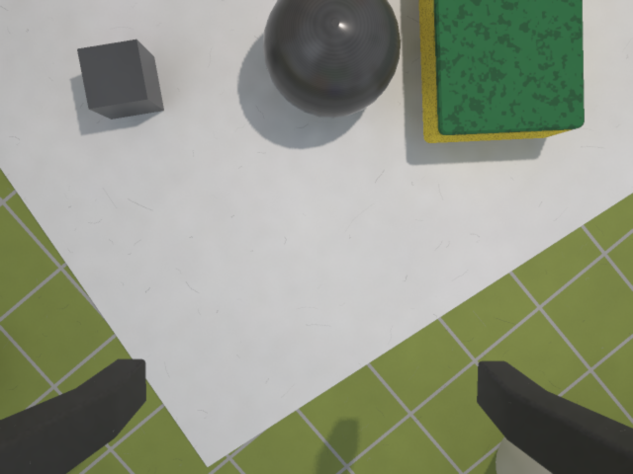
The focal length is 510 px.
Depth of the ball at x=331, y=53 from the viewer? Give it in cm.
Somewhere near 21.3 cm.
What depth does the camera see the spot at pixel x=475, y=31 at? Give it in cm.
Estimated at 23.9 cm.
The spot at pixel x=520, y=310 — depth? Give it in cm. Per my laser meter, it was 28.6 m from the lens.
I think there's been a mix-up: it looks like 28.6 cm, not 28.6 m.
